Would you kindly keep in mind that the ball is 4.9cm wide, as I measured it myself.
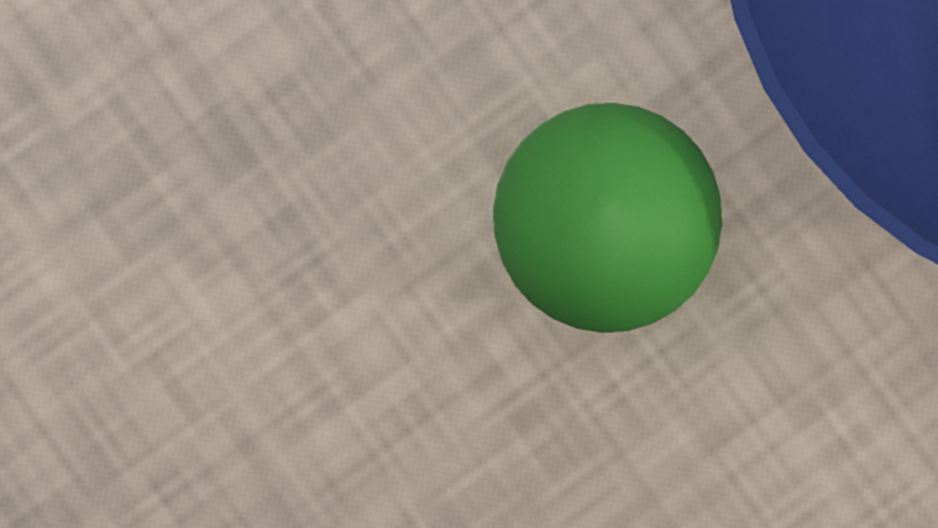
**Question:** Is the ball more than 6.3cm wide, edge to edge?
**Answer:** No.

